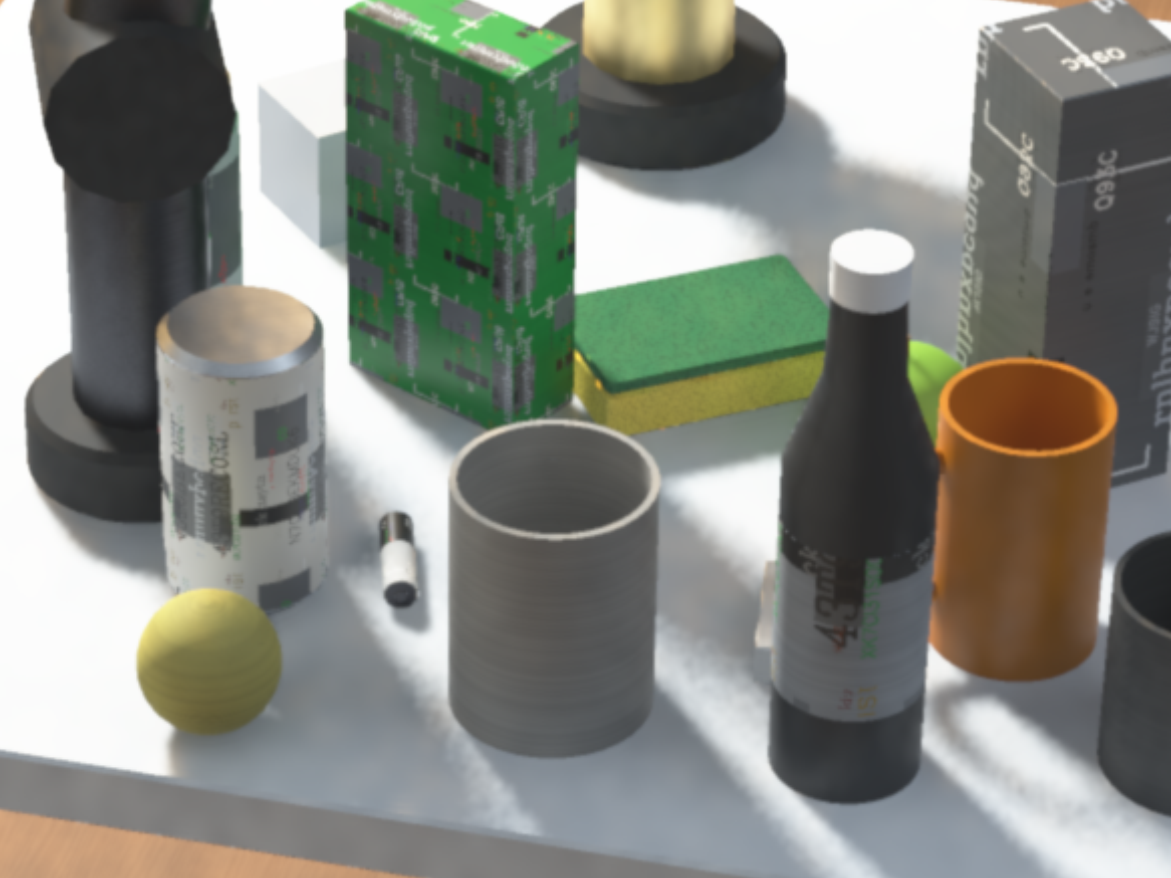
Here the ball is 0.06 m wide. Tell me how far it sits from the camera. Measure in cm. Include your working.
Physical span ≈ 6.0 cm (your figure)
Endpoints: (135, 662), (282, 662)
Apparent span = 282 − 135 = 147 px
Focal length ≈ 4640 px
Depth = focal length × physical span ÷ apparent span = 4640 × 6.0 ÷ 147 = 189.4 cm
